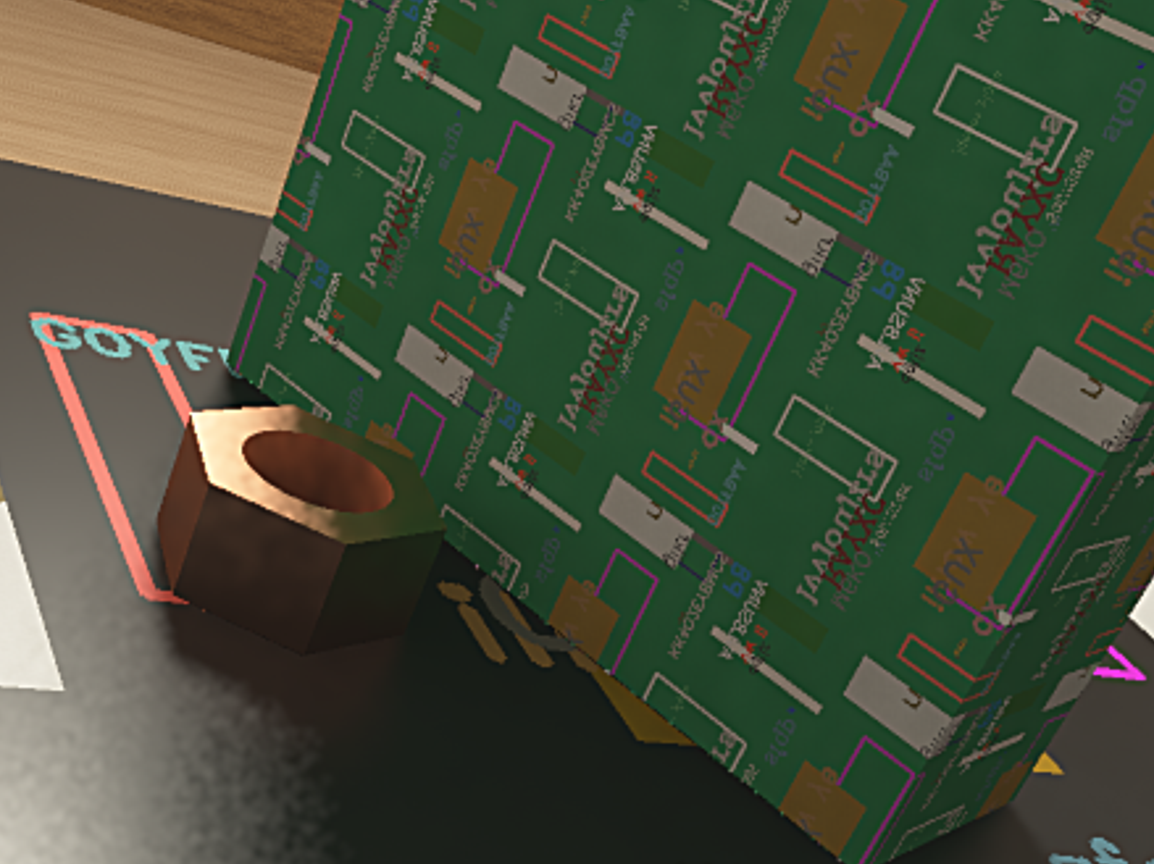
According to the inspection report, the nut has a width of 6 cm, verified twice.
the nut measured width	6 cm.
